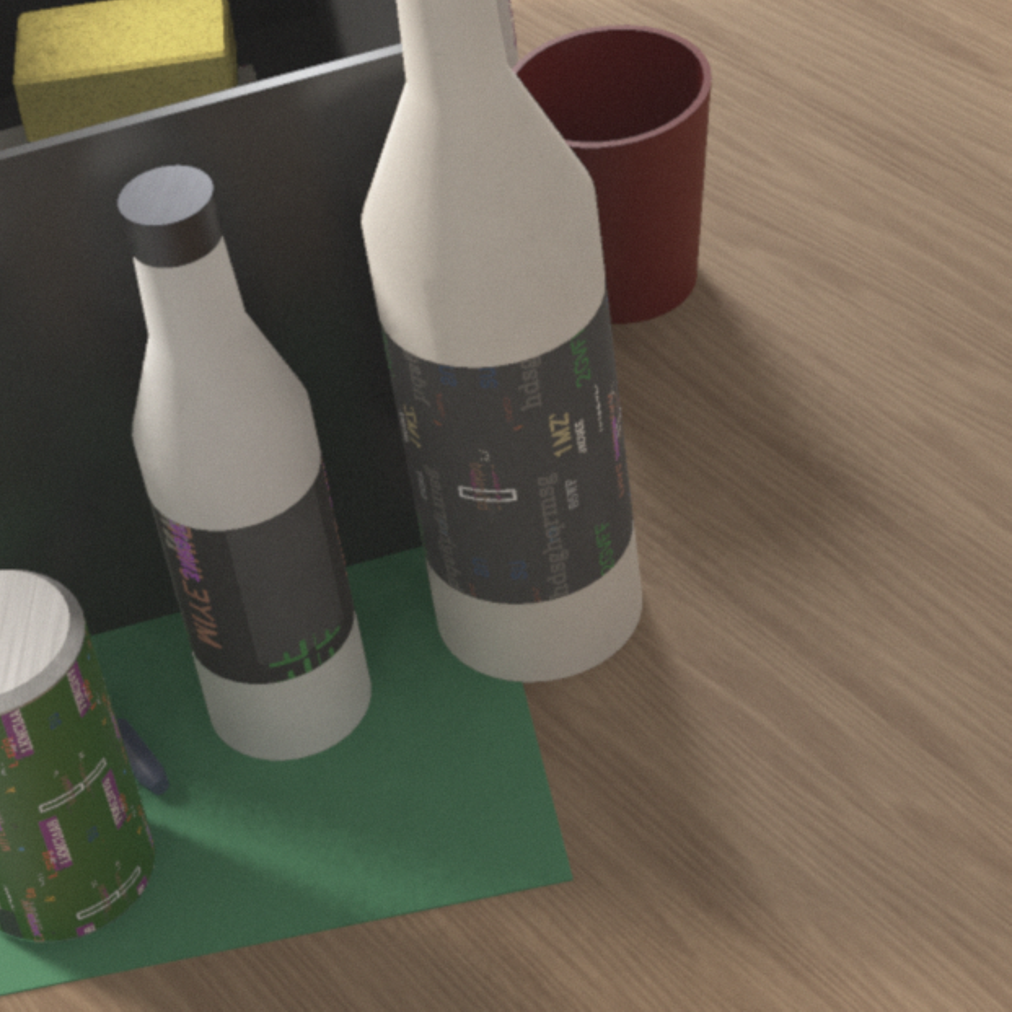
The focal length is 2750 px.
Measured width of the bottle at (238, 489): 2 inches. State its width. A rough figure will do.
The stated value is 2 inches.
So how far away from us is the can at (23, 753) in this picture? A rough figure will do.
30 inches.
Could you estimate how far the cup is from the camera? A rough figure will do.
It's 37 inches away.
